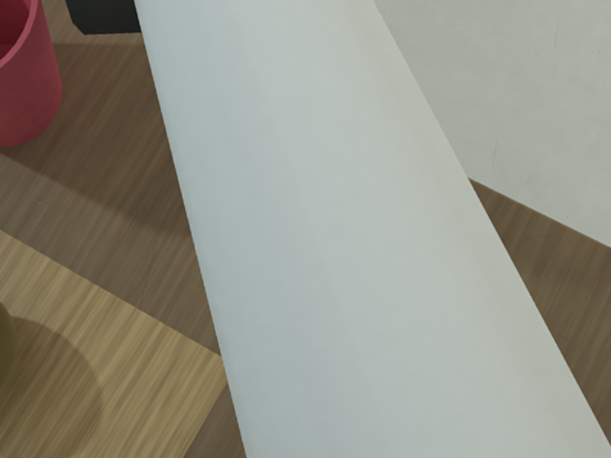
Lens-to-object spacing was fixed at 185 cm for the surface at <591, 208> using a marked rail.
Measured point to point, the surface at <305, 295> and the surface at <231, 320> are 4 cm apart.
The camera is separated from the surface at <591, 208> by 185 cm.
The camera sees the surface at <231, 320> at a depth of 34 cm.
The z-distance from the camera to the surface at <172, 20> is 44 cm.
